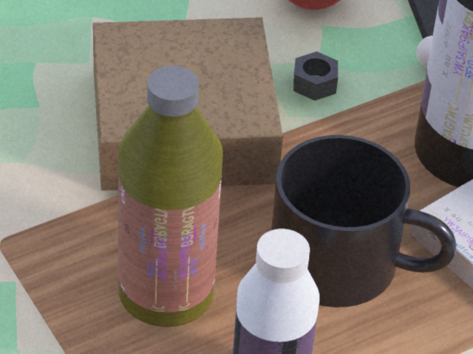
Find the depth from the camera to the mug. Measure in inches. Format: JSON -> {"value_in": 44.9}
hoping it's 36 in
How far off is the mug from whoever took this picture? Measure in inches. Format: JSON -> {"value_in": 44.9}
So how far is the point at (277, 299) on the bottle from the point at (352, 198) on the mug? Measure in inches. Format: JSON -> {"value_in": 8}
